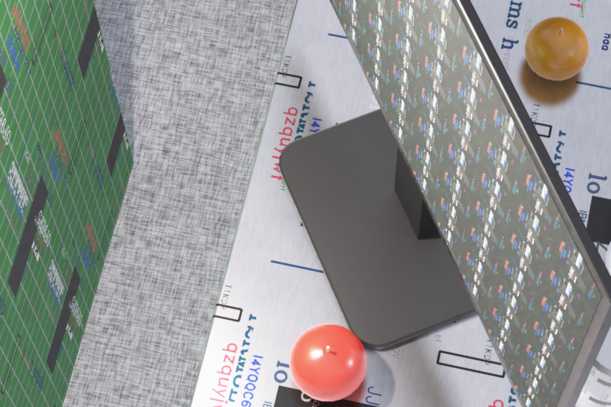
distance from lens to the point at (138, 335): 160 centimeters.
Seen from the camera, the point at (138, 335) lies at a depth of 160 centimeters.
